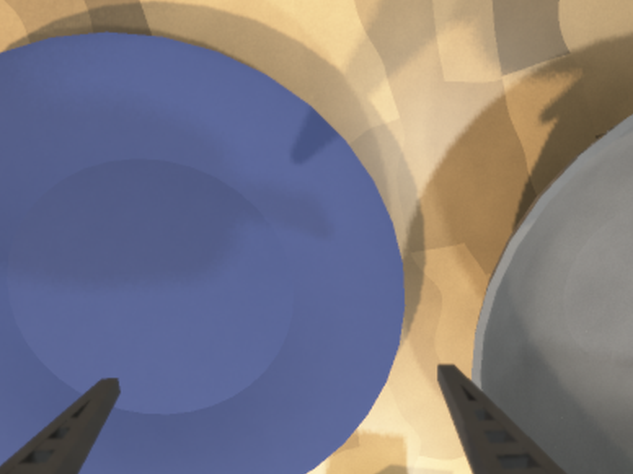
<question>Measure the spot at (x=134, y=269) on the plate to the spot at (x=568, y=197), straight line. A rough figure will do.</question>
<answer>Approximately 16 centimetres</answer>
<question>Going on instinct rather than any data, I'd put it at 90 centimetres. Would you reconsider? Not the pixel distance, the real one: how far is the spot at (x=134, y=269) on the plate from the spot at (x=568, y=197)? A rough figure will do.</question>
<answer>Approximately 16 centimetres</answer>
